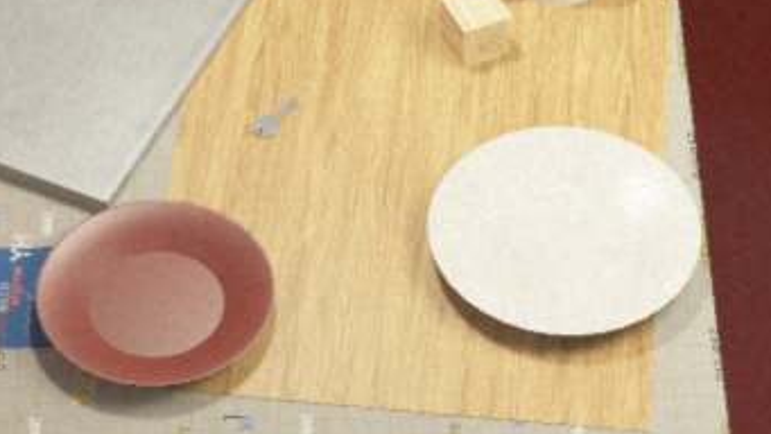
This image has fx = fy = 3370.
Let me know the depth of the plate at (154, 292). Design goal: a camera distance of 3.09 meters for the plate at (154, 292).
The depth is 2.52 meters.
